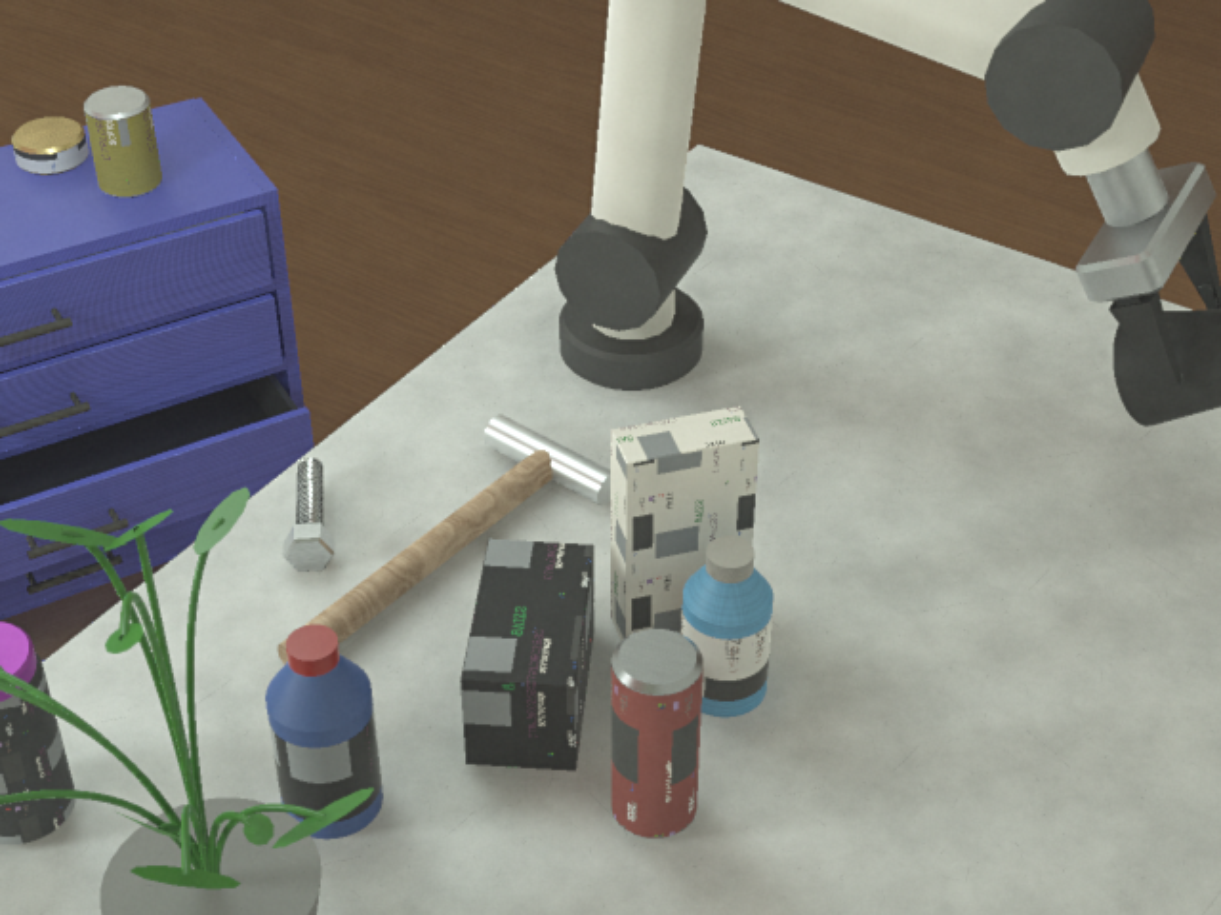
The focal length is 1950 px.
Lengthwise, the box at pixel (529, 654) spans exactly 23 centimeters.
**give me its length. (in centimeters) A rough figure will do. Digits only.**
23

